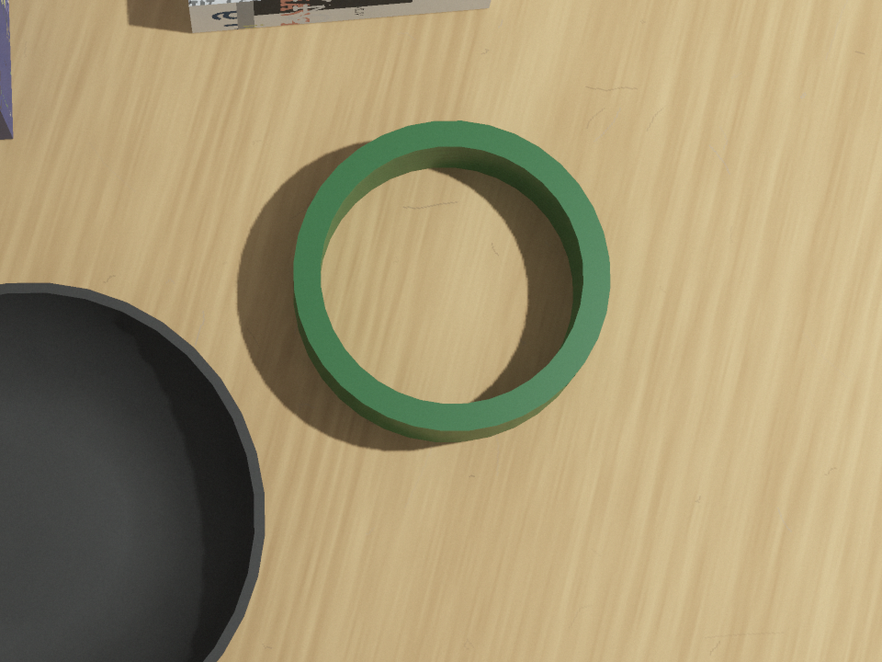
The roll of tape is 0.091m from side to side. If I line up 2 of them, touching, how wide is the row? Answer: 0.182m
